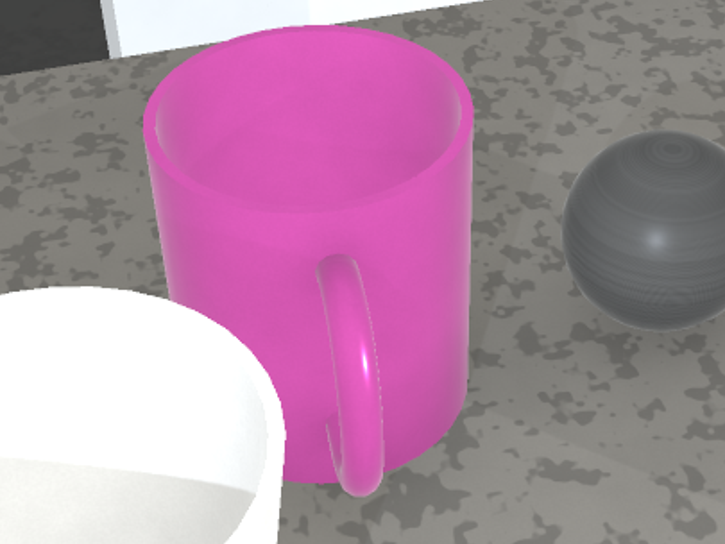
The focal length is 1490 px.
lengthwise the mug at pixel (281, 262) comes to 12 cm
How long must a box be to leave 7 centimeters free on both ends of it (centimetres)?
26 centimeters
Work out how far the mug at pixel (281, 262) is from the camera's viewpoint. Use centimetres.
About 34.2 centimeters
